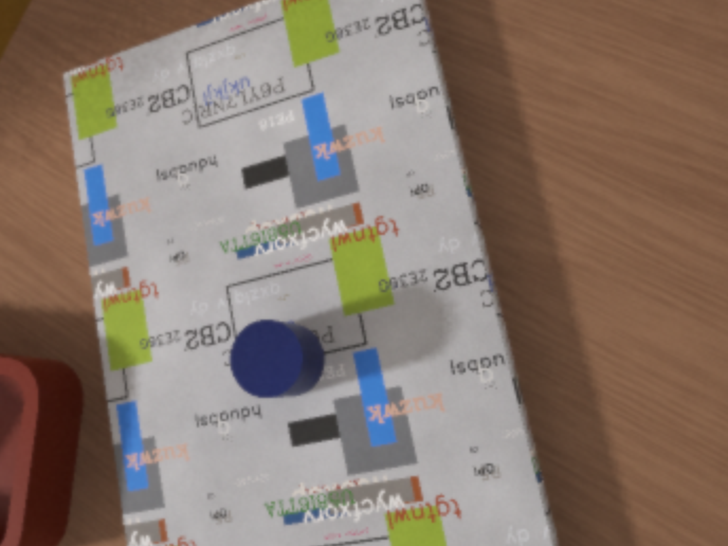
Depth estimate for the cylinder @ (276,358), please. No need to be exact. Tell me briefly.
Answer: Close to 0.3 m.
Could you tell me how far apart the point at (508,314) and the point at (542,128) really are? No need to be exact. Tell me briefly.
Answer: My estimate is 0.07 m.
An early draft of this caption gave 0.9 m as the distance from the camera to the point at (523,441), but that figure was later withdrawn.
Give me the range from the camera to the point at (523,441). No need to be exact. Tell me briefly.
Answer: It's roughly 0.3 m from the lens.
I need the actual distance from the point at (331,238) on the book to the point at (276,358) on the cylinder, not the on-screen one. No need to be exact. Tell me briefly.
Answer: Around 0.06 m, point to point.
